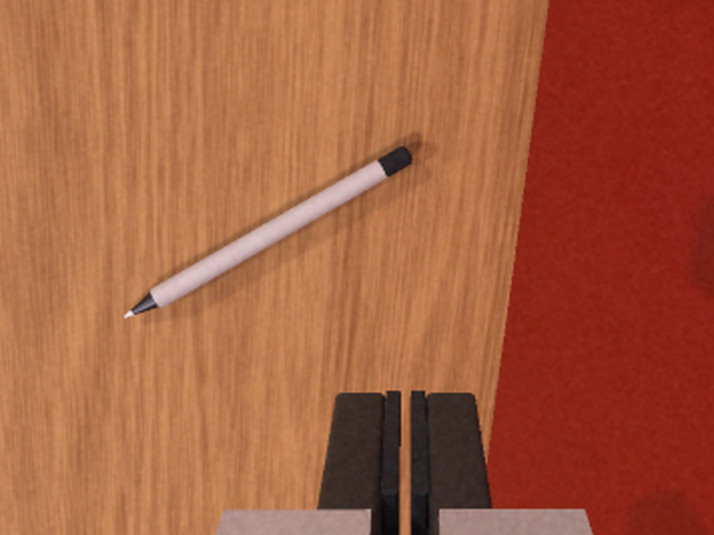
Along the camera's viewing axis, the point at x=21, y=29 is 0.233 meters out.
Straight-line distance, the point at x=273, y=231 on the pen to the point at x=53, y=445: 0.111 meters.
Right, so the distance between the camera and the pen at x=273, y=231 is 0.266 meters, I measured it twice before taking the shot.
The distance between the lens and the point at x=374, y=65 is 0.26 meters.
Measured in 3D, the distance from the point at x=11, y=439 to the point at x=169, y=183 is 0.107 meters.
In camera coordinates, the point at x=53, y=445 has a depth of 0.285 meters.
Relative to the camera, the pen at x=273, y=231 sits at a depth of 0.266 meters.
